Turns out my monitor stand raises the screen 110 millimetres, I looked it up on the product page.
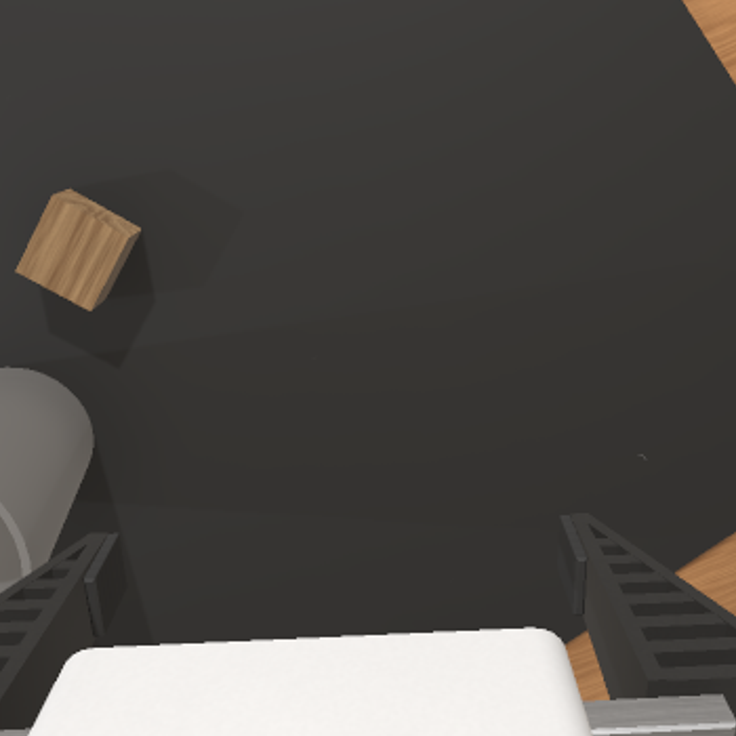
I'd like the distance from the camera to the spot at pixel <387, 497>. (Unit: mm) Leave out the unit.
391
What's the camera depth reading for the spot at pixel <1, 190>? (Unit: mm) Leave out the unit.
347
